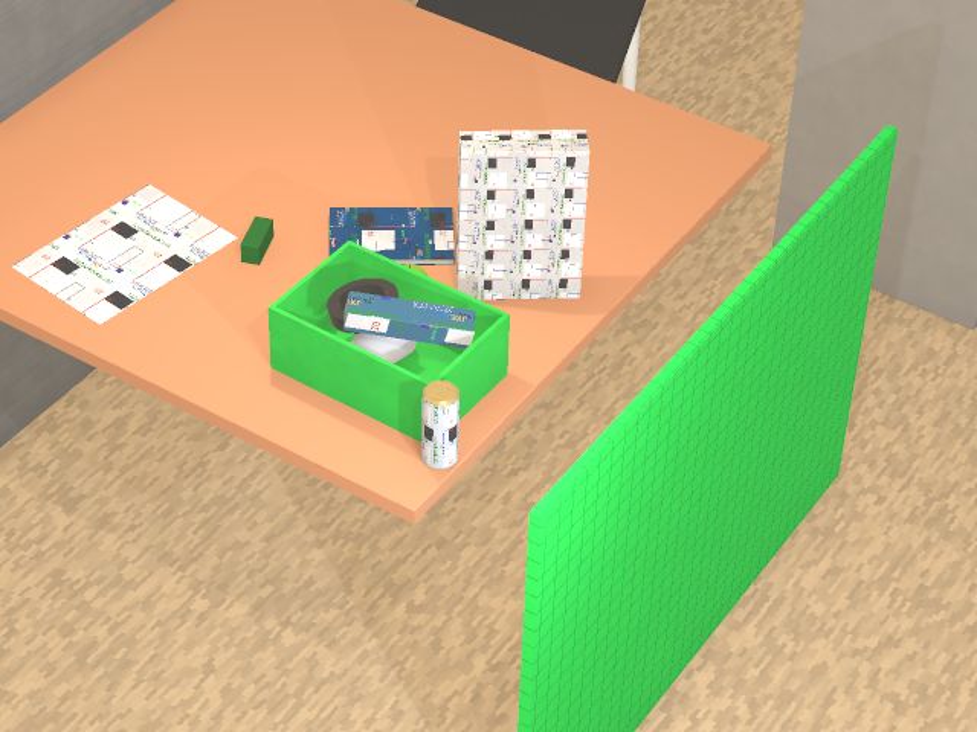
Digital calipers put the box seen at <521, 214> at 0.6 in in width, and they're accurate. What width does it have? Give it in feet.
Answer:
Roughly 0.6 ft. The 0.6 in figure must have the wrong number or unit.
